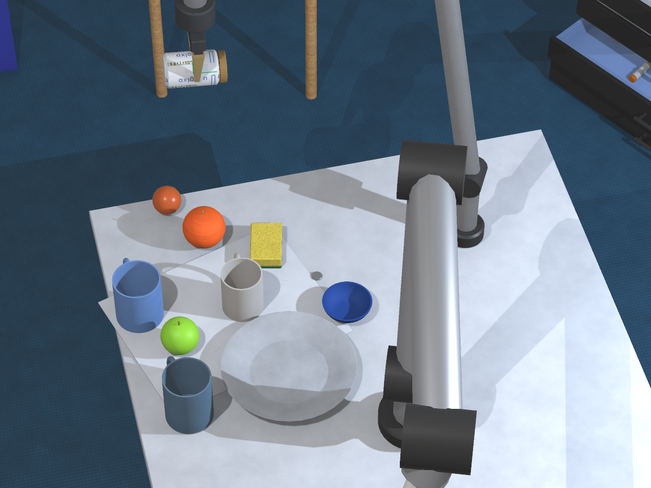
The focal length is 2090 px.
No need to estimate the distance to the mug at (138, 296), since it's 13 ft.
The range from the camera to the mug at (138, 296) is 13 ft.
